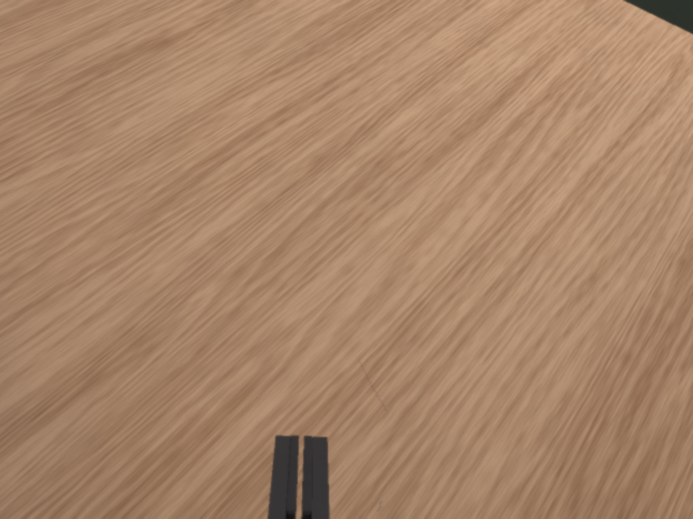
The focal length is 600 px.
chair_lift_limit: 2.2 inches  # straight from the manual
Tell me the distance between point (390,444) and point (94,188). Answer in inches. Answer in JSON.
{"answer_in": 5.3}
